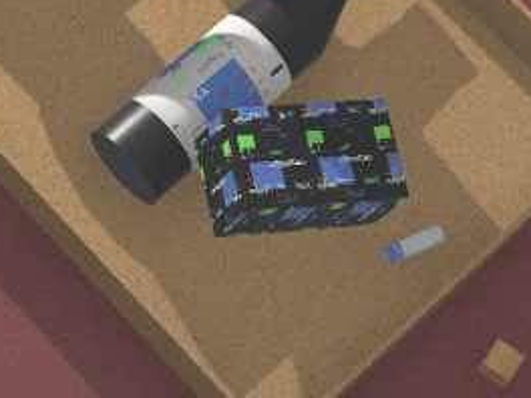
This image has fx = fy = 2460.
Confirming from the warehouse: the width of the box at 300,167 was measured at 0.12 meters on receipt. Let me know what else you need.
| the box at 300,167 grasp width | 0.12 meters |
